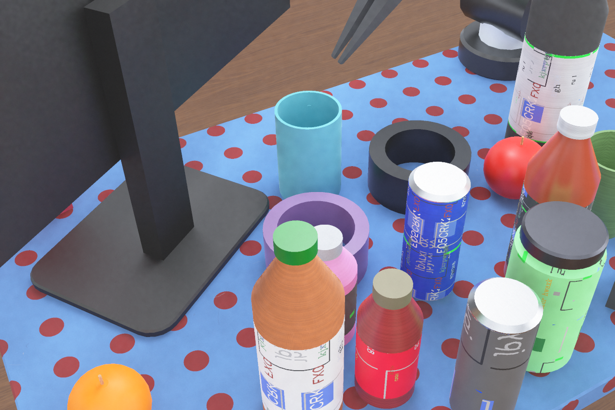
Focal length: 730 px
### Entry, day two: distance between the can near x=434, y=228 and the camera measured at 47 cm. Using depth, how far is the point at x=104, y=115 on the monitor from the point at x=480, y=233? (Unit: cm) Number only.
29.5

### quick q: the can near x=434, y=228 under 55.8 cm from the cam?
Yes

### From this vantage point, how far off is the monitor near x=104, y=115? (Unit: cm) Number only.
46.5

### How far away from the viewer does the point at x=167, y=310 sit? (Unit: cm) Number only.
51

